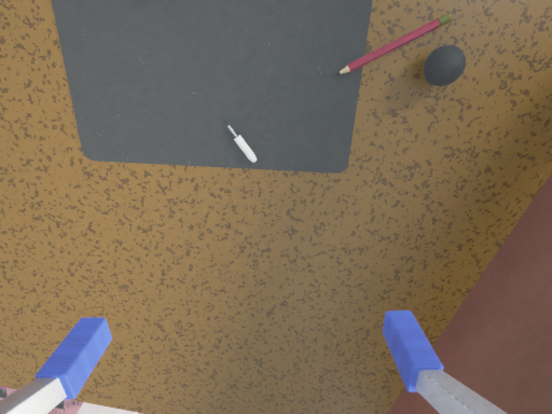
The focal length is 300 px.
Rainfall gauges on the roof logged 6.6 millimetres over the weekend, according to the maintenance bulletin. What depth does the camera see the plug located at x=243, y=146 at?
393 millimetres

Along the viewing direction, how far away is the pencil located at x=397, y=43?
346 millimetres

